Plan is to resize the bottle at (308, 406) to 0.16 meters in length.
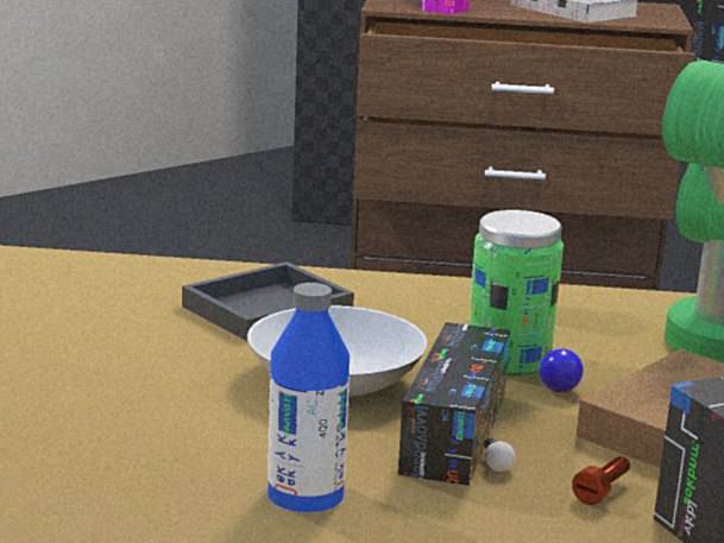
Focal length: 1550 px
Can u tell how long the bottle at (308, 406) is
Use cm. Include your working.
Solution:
Distance from the camera ≈ 125.4 cm
Edges: (304, 511), (313, 283)
Apparent span = √((313 - 304)² + (511 - 283)²) = 228 px
Real span = distance from the camera · apparent span / focal length = 125.4 · 228 / 1550 = 18.4 cm
